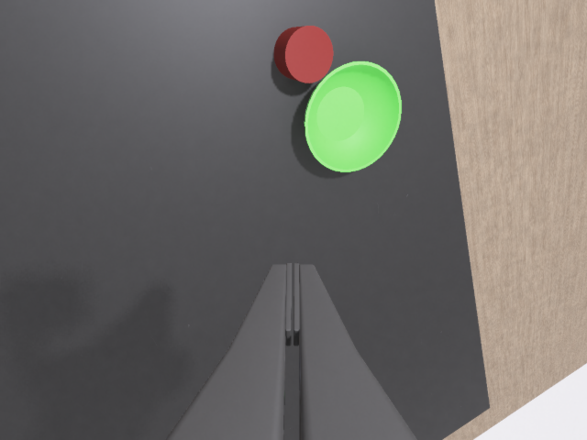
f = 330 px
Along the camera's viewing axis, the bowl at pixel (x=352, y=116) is 39 centimetres out.
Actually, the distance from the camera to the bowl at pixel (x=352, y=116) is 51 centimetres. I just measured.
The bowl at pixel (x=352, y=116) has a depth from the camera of 51 centimetres.
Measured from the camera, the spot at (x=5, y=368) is 51 centimetres away.
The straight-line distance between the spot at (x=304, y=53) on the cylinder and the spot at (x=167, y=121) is 19 centimetres.
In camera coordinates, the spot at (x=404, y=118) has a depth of 55 centimetres.
